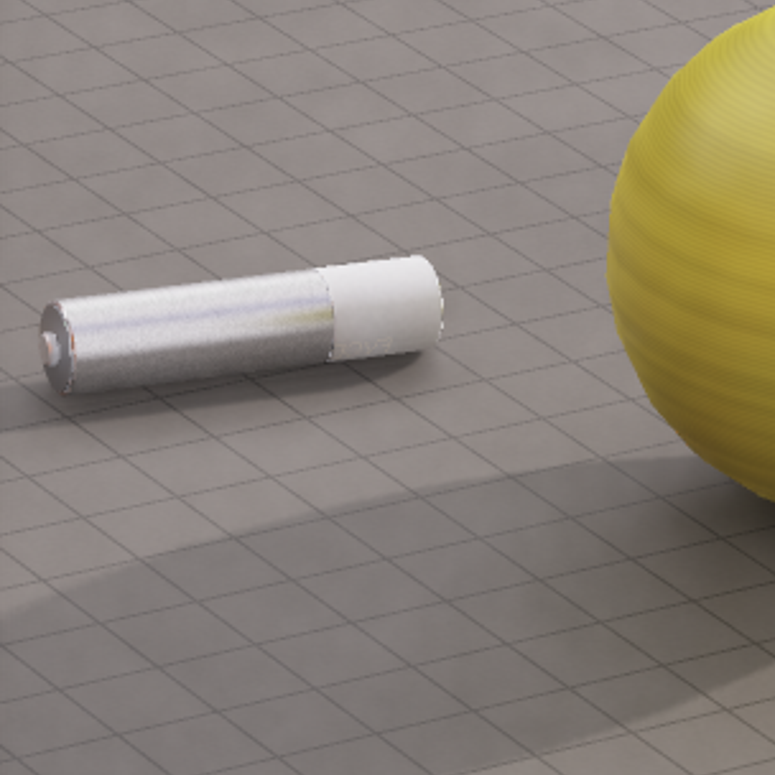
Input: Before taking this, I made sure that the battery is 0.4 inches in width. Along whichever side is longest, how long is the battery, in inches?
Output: approx. 1.8 inches
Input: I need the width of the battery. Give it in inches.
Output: 0.4 inches
